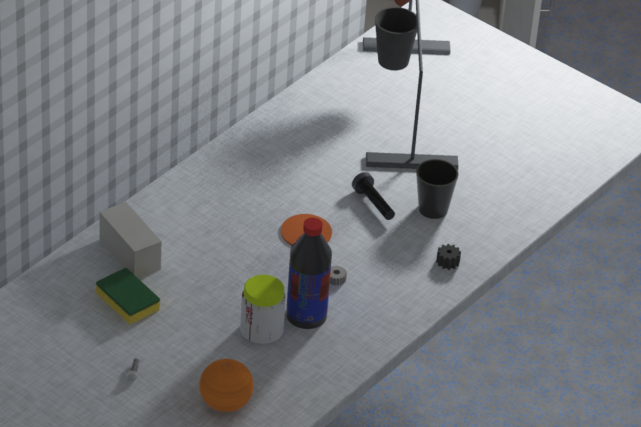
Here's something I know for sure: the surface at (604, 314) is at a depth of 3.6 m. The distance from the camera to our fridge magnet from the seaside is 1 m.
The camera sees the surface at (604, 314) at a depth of 3.6 m.
